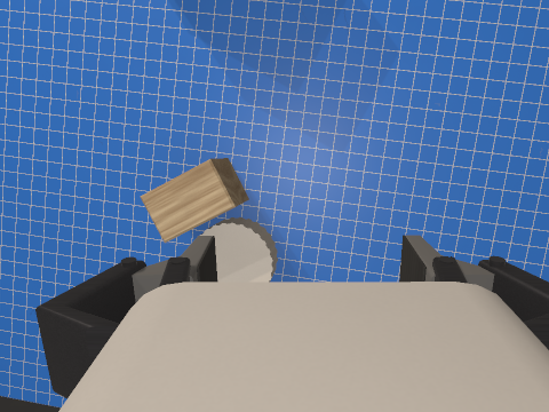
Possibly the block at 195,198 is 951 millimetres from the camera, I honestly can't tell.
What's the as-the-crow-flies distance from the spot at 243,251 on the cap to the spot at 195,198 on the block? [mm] 45
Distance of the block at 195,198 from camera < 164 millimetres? Nope.
